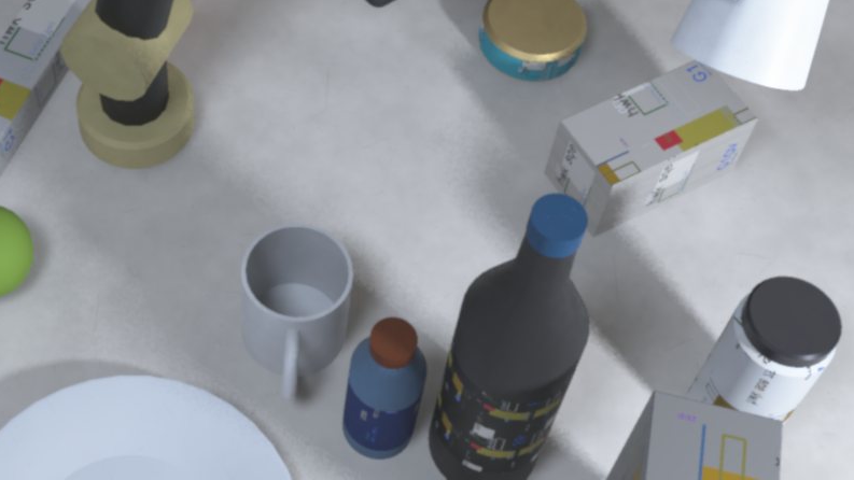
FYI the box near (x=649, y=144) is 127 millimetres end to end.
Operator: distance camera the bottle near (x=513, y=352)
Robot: roughly 698 millimetres
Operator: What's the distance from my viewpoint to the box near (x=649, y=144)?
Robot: roughly 899 millimetres
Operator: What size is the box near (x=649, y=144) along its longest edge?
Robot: 127 millimetres
